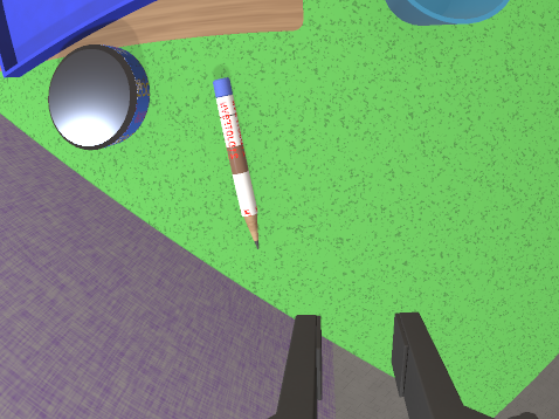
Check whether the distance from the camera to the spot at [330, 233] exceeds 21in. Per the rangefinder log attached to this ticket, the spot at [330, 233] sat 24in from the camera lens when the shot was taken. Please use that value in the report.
Yes
